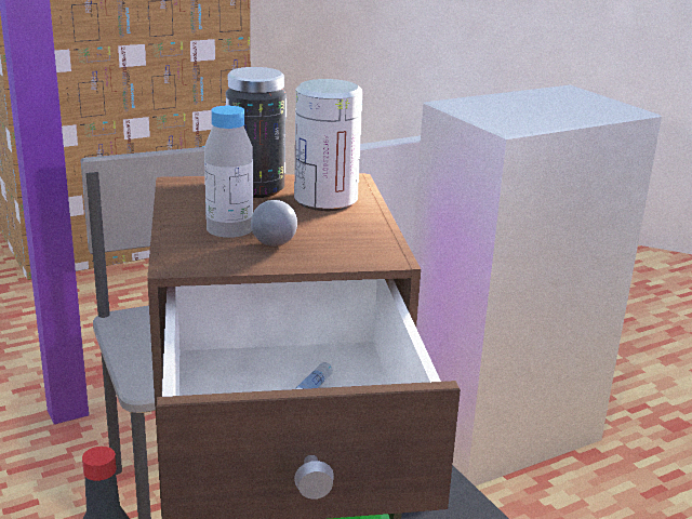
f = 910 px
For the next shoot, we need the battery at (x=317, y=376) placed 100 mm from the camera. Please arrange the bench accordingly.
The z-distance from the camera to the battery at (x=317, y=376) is 839 mm.
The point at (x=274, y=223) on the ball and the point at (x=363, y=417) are 234 mm apart.
